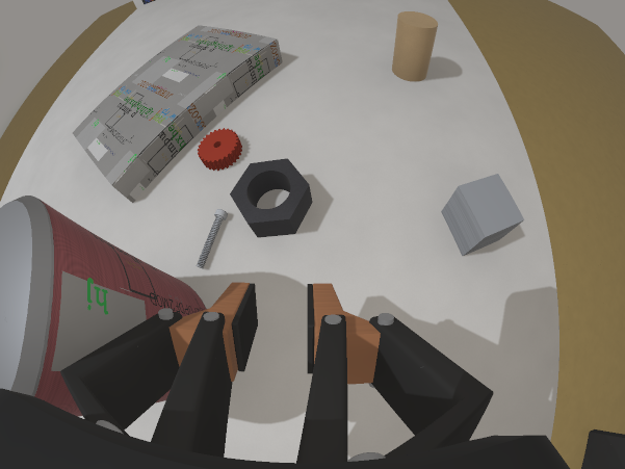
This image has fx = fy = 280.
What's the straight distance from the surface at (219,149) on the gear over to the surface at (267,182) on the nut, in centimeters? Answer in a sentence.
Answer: From the surface at (219,149) on the gear to the surface at (267,182) on the nut it is 4.6 centimeters.
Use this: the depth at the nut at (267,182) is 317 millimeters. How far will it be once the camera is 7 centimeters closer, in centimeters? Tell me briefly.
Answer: That comes to 24.7 centimeters.
